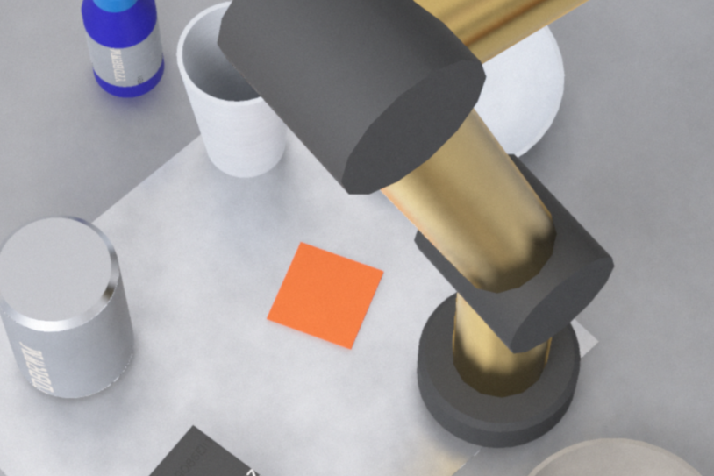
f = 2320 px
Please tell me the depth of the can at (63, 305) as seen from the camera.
Along the camera's viewing axis, the can at (63, 305) is 1.318 m out.
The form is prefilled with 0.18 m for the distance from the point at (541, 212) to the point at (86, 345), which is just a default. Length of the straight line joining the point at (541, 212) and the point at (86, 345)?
A string stretched from the point at (541, 212) to the point at (86, 345) would measure 0.307 m.
